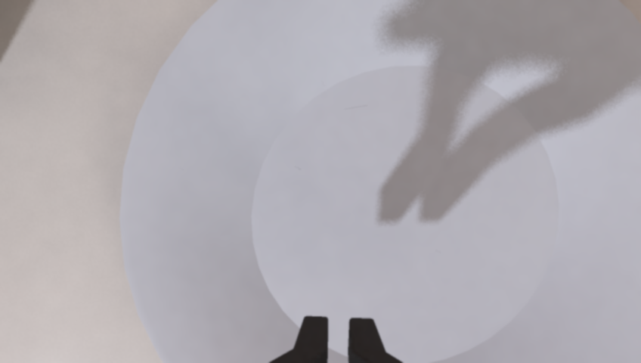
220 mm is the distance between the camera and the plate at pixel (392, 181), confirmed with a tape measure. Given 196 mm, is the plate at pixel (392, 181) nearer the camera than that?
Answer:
No
